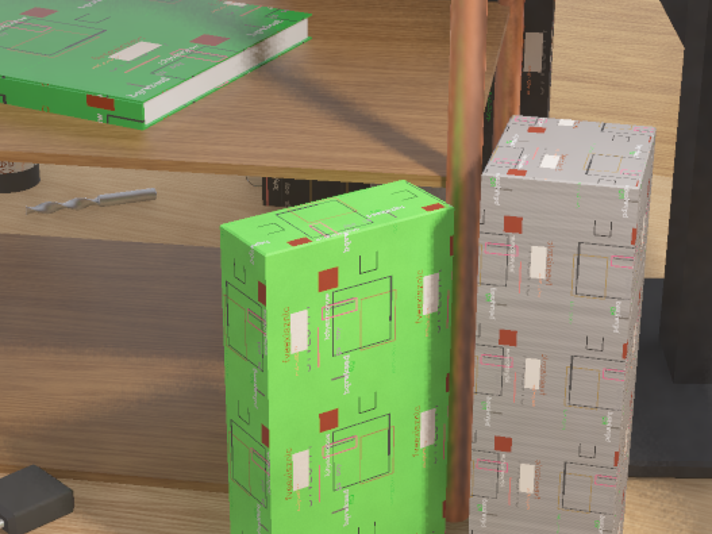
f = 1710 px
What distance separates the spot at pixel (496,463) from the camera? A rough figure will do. 29 inches
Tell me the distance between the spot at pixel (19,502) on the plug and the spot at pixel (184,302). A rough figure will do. 10 inches
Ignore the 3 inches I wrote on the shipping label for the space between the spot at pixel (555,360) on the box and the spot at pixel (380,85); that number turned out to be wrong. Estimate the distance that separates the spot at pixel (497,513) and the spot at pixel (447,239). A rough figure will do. 5 inches
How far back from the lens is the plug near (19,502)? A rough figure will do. 32 inches
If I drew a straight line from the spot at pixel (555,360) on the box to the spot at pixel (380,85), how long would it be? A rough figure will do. 9 inches
